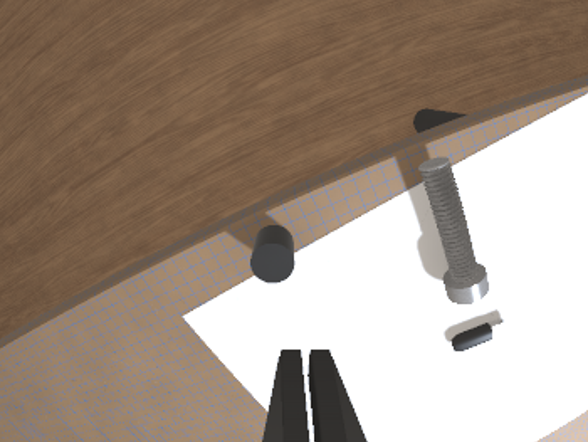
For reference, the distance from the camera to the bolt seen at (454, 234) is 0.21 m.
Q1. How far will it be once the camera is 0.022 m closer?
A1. 0.188 m.

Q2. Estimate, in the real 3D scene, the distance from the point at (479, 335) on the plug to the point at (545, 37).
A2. 1.256 m.

